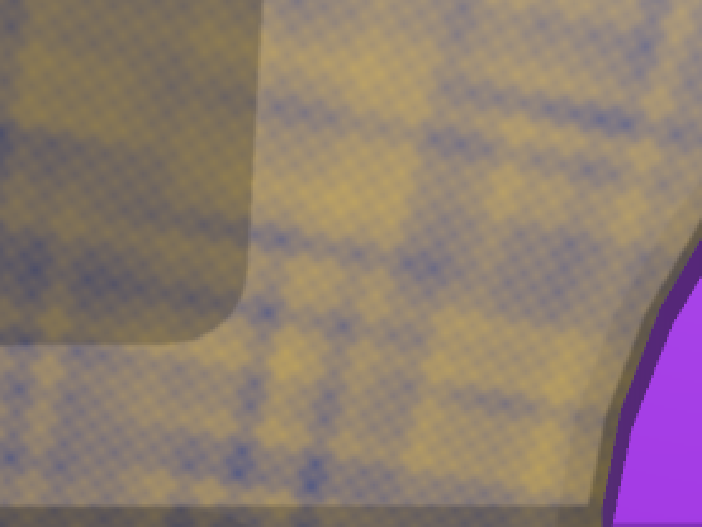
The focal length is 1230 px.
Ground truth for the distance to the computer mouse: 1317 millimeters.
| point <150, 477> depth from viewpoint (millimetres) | 96 |
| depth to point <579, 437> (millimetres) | 94 |
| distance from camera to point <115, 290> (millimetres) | 92 |
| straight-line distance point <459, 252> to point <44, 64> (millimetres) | 32 |
